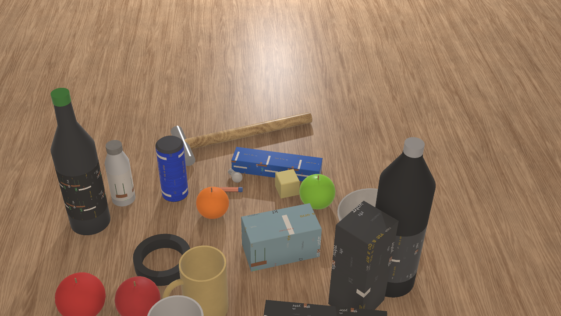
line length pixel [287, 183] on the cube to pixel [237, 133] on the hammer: 8 inches
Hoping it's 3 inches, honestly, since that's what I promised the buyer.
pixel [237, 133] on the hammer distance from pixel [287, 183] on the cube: 8 inches
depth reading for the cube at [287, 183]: 53 inches
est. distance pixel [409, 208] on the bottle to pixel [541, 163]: 22 inches
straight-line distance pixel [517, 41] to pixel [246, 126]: 33 inches
